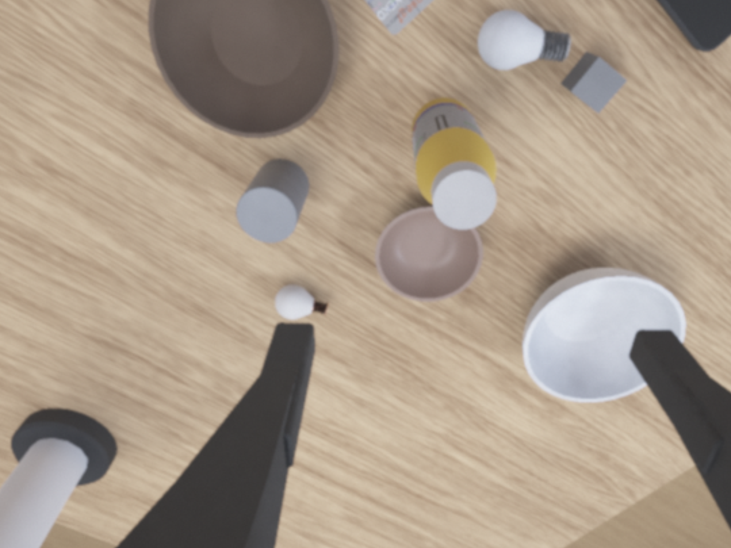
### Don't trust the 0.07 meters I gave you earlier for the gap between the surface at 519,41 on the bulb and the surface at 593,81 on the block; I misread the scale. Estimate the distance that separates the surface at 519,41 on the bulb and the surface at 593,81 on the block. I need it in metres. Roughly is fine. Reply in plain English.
Straight-line distance, the surface at 519,41 on the bulb to the surface at 593,81 on the block: 0.06 meters.

